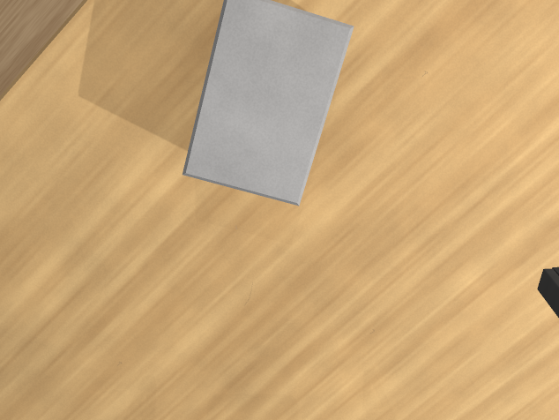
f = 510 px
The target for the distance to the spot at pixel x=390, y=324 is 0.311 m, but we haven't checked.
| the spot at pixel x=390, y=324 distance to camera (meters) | 0.274 |
